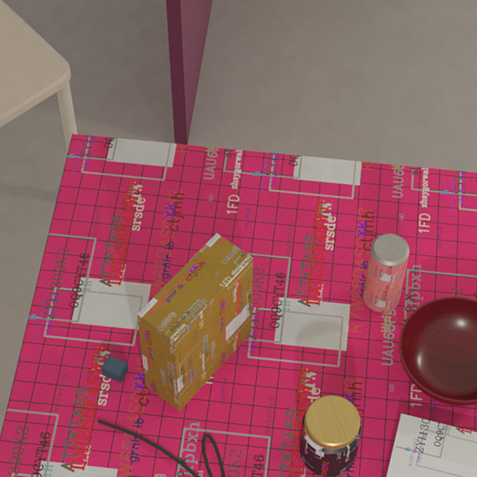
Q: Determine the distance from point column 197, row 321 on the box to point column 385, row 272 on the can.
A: ~0.29 m
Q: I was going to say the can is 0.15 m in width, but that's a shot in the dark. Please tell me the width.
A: ~0.05 m
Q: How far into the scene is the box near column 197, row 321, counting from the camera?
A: ~1.65 m
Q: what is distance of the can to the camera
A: ~1.79 m
